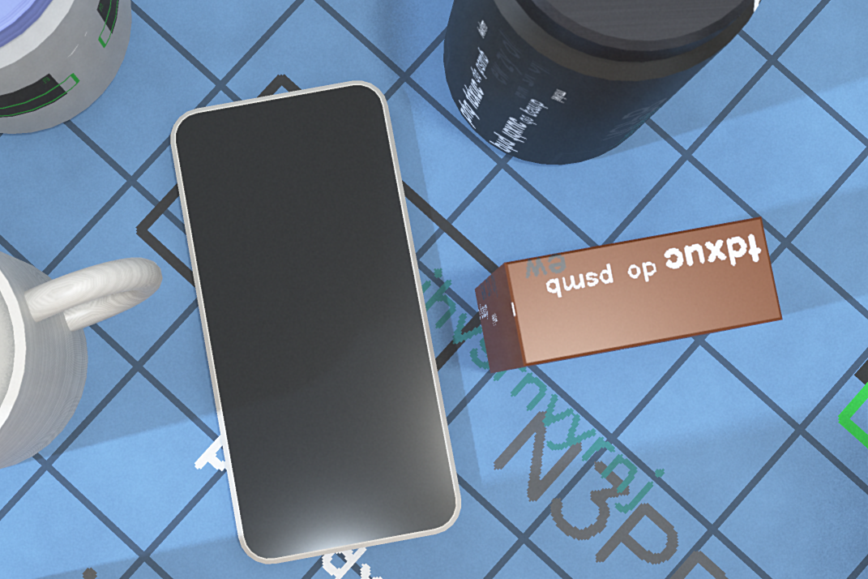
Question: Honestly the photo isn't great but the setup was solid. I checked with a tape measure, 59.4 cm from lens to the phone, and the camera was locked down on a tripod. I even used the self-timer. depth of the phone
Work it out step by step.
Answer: Depth ≈ 59.4 cm (from the question)
So the depth is 59.4 cm.
